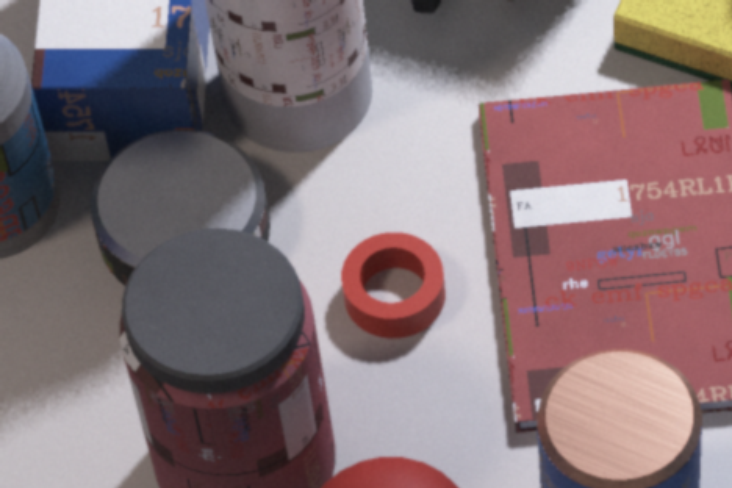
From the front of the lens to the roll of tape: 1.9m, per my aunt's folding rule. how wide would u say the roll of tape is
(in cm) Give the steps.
Depth = 190.0 cm (as stated)
Edges: (342, 292), (443, 278)
Apparent span = sqrt((443 - 342)^2 + (292 - 278)^2) = 102 px
Focal length ≈ 3270 px
Actual span = depth * apparent span / focal length = 190.0 * 102 / 3270 = 5.9 cm
